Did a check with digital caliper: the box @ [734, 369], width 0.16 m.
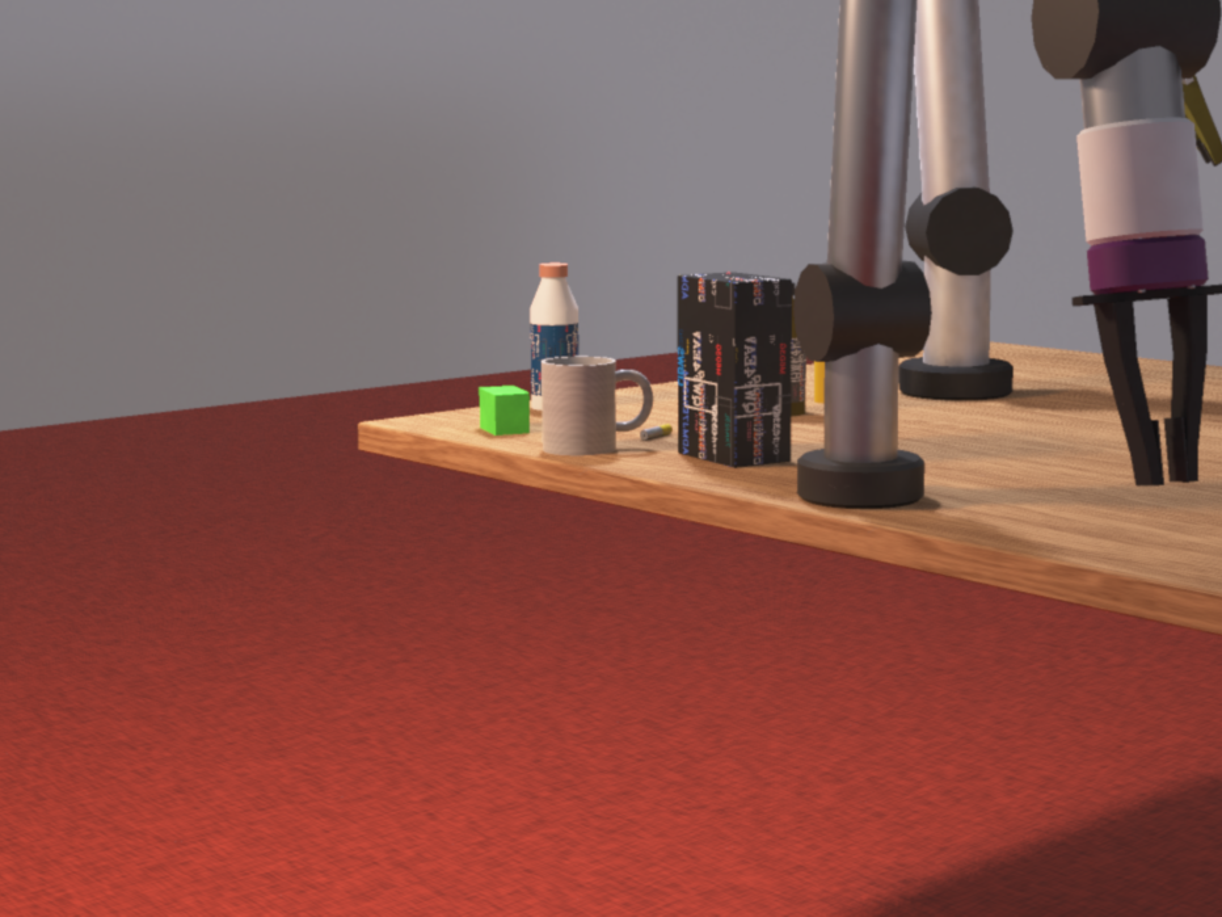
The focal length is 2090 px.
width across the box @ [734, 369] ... 0.16 m.
